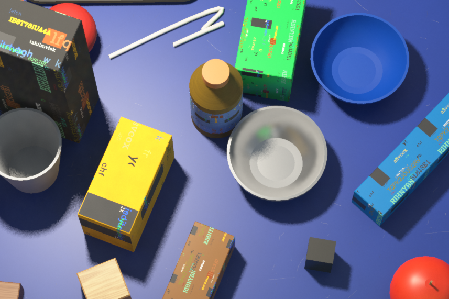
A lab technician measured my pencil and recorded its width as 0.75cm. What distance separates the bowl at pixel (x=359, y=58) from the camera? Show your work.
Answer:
True span ≈ 11.1 cm
Opposite edges: (317, 79), (402, 36)
Span in pixels = √((402 - 317)² + (79 - 36)²) = 95 px
Focal length ≈ 1430 px
Depth = focal length · true span / span in pixels = 1430 · 11.1 / 95 = 167.1 cm
